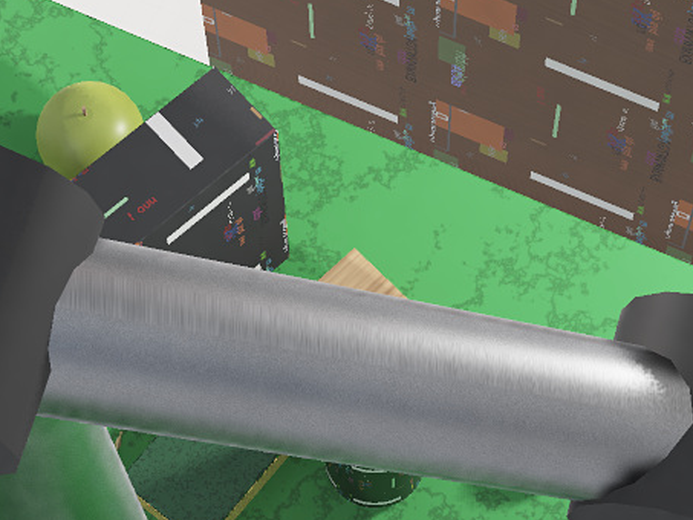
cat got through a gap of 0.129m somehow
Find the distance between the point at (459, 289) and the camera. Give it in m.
1.715m
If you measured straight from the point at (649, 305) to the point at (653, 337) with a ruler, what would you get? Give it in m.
0.018m
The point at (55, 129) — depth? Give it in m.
1.695m
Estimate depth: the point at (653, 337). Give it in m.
1.06m
